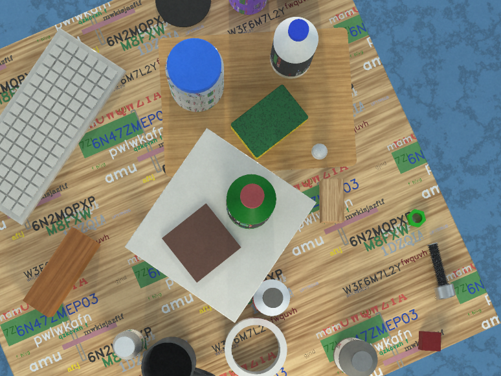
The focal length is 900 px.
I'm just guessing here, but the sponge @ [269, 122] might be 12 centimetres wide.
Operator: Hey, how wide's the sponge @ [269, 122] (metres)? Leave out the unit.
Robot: 0.07
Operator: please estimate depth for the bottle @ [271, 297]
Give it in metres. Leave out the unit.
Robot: 1.33
